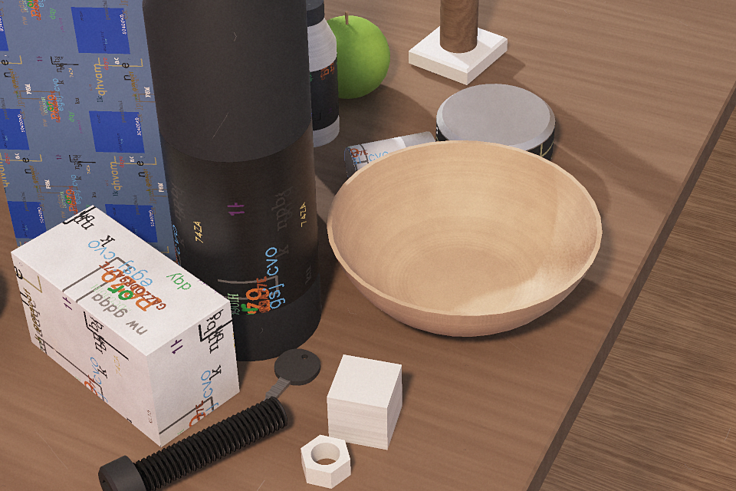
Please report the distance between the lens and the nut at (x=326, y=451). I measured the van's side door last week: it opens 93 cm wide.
I'd say 83 cm.
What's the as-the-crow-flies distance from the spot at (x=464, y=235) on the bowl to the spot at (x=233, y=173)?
The distance is about 22.6 cm.
